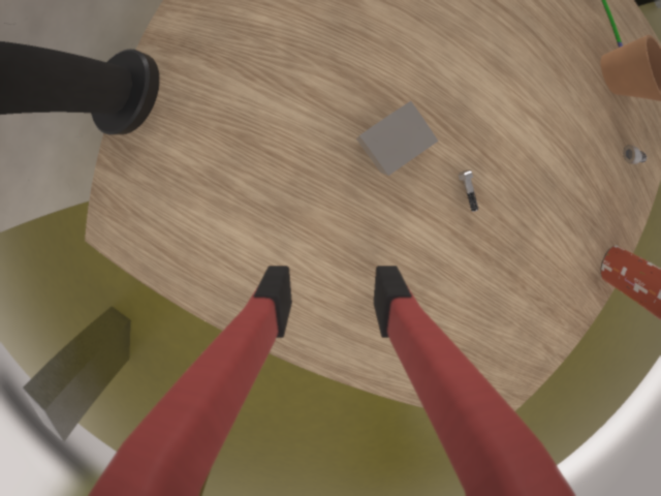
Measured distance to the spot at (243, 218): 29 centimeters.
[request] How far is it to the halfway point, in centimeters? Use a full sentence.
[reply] Going by the figure you gave, it's 14.5 cm.
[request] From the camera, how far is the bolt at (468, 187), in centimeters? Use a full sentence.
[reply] In camera coordinates, the bolt at (468, 187) has a depth of 25.9 cm.
